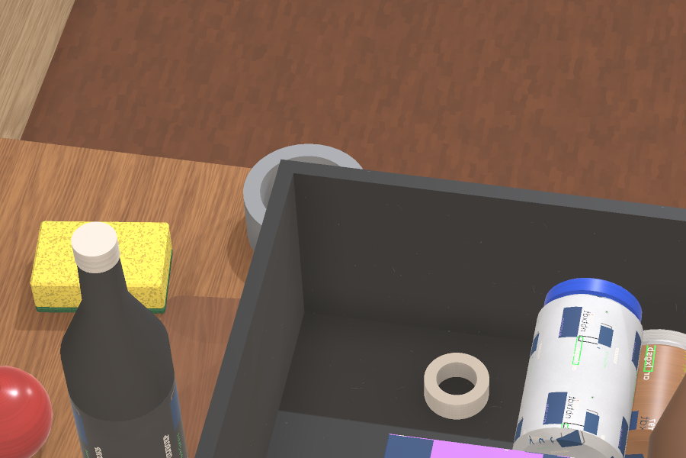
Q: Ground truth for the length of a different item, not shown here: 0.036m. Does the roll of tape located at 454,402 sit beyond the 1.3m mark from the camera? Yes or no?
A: Yes
